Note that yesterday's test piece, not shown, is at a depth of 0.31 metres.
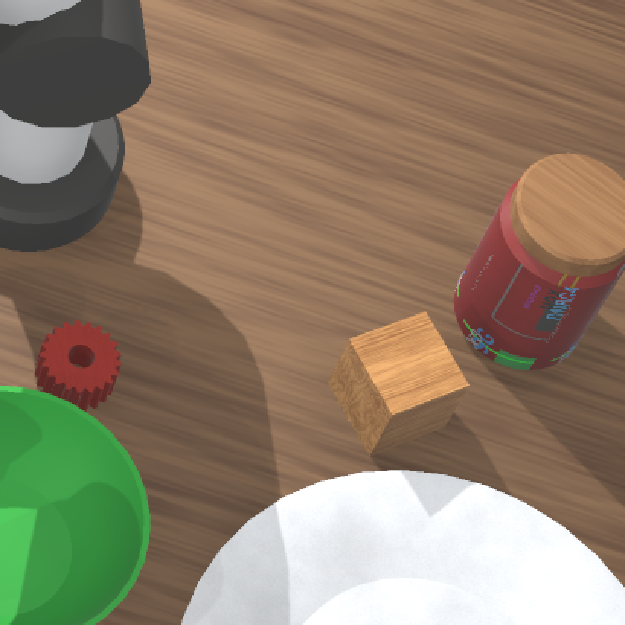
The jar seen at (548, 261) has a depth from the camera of 1.35 metres.
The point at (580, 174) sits 1.37 metres from the camera.
